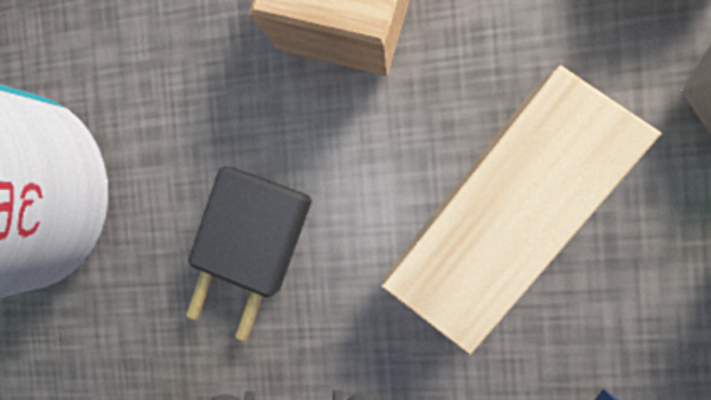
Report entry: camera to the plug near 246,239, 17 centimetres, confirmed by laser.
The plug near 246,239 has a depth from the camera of 17 centimetres.
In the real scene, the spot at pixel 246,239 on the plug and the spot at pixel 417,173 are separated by 6.2 centimetres, point to point.
